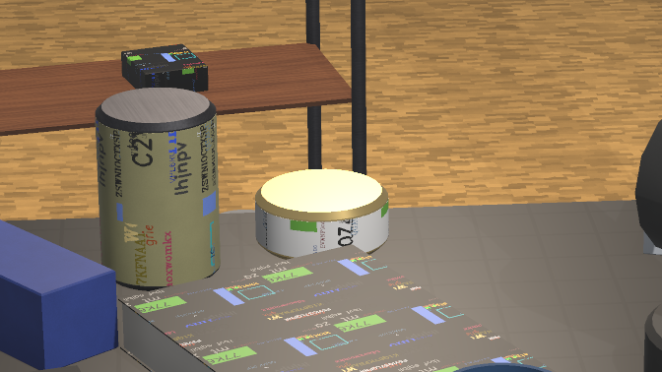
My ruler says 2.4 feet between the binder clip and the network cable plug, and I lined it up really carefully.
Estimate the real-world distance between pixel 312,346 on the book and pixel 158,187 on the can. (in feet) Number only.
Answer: 0.6
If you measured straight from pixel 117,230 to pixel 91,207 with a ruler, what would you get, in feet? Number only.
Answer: 6.5
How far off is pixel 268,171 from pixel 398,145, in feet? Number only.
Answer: 0.7
